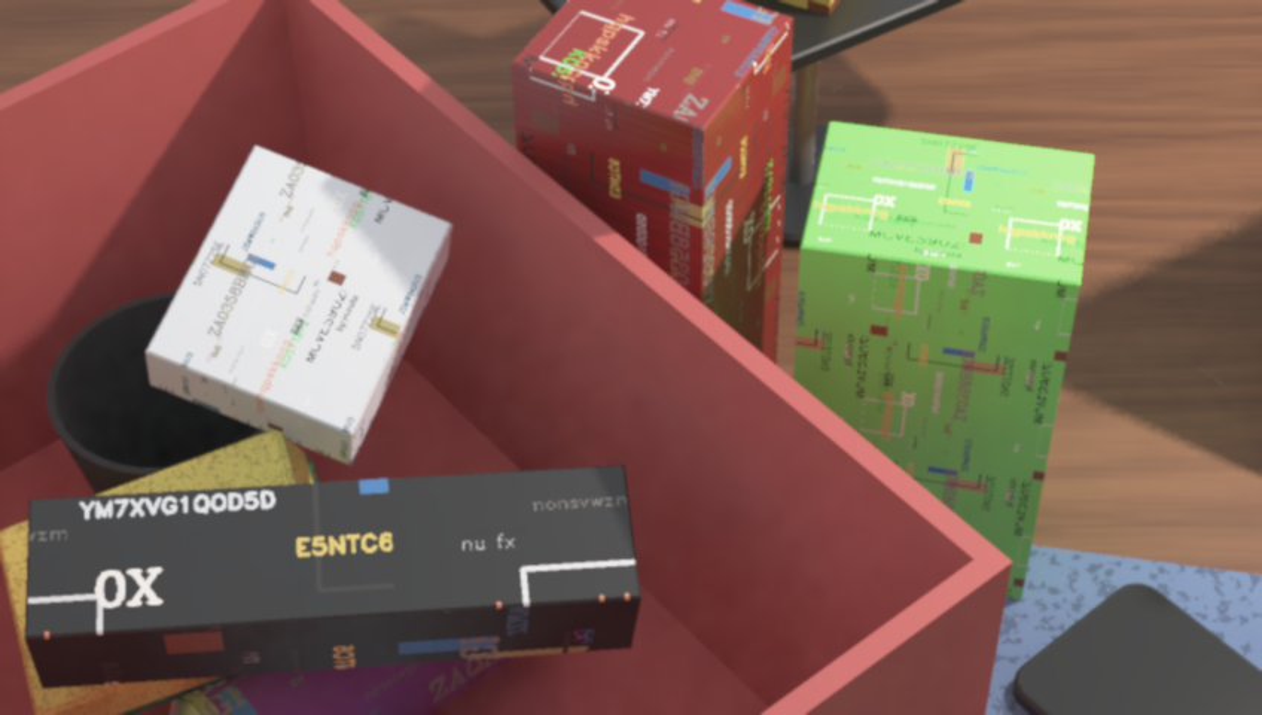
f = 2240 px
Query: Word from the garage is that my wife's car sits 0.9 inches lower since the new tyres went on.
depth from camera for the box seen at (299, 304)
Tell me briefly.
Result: Roughly 29.8 inches.
